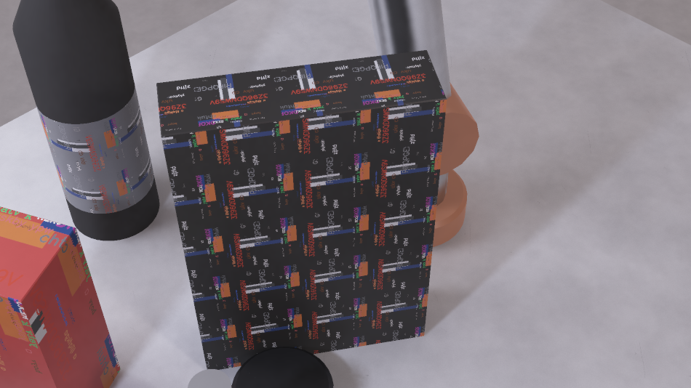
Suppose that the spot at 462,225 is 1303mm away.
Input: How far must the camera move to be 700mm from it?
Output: 603mm
